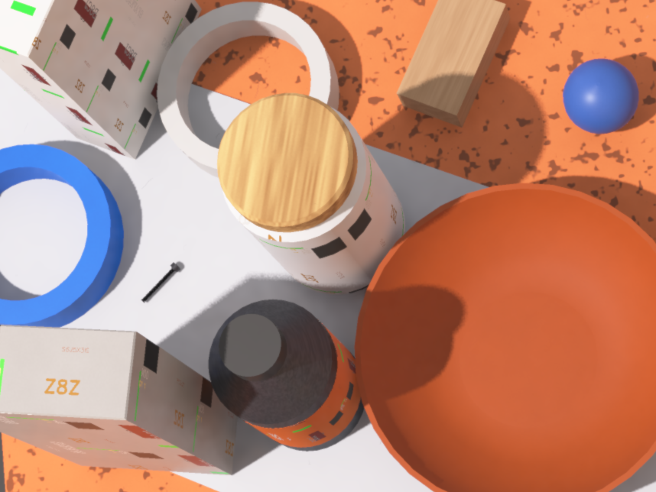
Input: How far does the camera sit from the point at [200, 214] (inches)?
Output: 42
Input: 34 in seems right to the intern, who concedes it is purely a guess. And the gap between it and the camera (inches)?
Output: 42
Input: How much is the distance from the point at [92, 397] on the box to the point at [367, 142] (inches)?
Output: 11
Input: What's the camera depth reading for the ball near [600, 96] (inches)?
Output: 39
